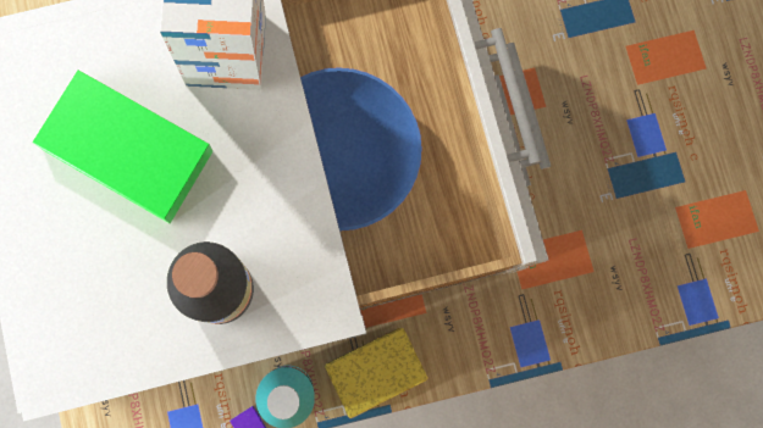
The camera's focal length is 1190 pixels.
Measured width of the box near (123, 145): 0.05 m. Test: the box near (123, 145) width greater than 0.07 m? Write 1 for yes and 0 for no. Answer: 0
